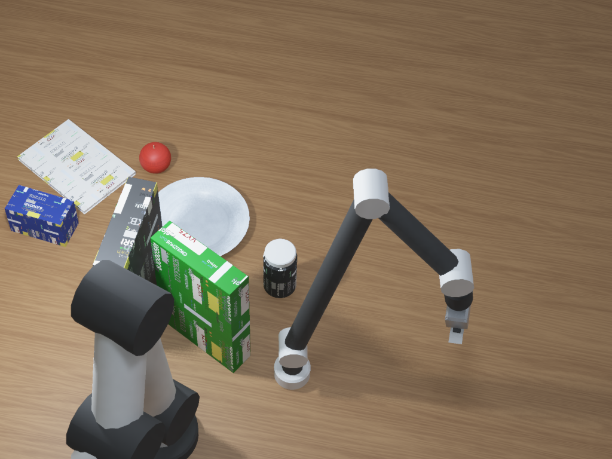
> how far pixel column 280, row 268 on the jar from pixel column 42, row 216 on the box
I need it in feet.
About 1.7 feet.
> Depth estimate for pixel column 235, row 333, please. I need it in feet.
About 7.4 feet.
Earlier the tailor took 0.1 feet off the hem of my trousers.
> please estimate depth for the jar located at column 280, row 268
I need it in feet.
About 7.8 feet.
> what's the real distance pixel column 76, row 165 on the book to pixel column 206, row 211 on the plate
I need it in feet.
About 1 foot.
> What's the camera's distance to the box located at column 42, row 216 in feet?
About 8.1 feet.
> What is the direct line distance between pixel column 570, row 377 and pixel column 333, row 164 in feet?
About 2.3 feet.
